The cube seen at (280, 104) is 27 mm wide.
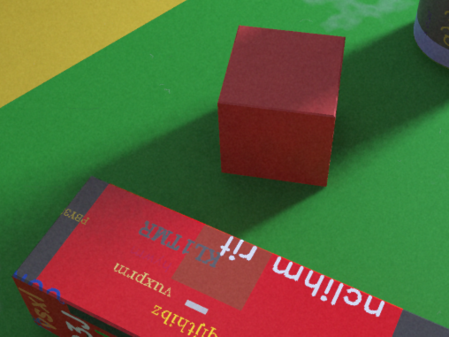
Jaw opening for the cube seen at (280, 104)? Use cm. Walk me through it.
True size ≈ 2.7 cm, as given
No estimate is needed, so the answer is 2.7 cm.
